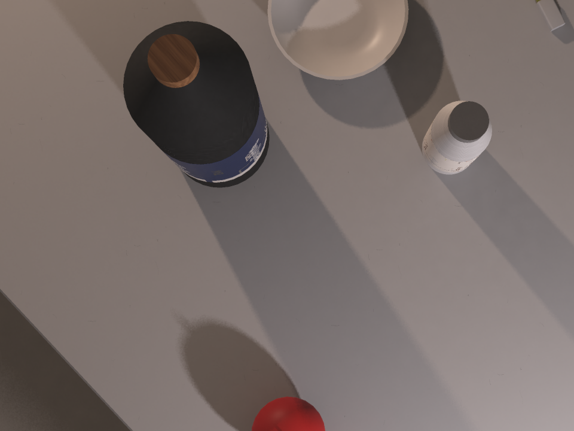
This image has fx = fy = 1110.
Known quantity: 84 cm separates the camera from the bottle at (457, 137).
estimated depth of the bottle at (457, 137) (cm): 84
